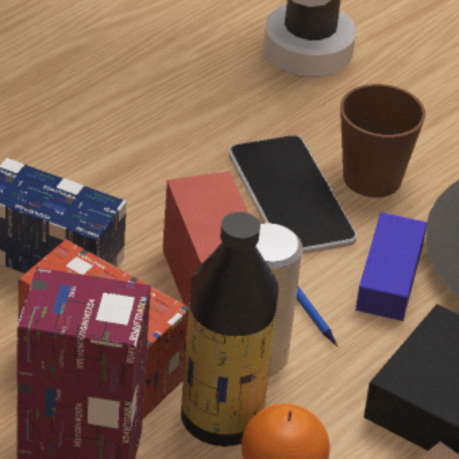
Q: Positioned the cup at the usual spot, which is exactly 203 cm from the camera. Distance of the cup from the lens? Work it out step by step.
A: Distance from the camera ≈ 203.0 cm, as given
Answer: 203.0 cm
